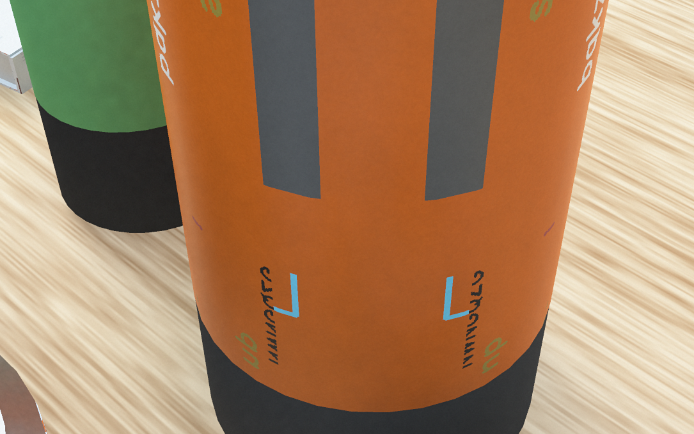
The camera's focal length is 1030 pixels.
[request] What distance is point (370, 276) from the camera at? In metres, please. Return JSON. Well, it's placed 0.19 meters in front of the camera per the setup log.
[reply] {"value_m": 0.19}
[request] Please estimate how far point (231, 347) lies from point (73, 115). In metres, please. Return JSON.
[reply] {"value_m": 0.099}
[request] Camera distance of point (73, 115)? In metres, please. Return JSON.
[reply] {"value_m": 0.287}
